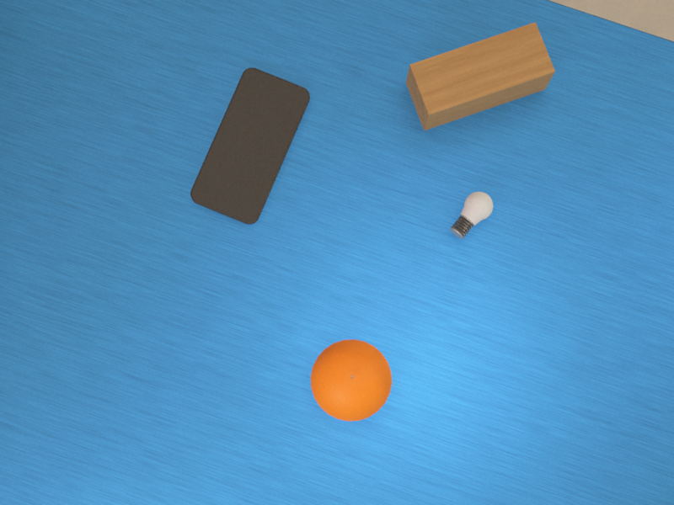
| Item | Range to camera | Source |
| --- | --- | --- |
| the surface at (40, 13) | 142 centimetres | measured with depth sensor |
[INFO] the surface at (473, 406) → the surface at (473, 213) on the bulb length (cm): 20
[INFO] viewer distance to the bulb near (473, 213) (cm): 136
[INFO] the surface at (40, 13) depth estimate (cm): 142
